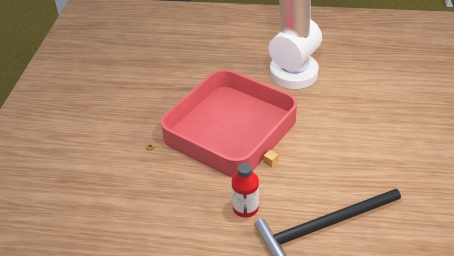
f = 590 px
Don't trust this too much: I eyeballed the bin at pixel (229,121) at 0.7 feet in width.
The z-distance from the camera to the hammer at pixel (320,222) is 4.1 feet.
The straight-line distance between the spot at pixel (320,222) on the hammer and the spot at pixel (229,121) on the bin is 1.3 feet.
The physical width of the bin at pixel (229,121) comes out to 0.9 feet.
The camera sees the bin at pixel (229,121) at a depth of 5 feet.
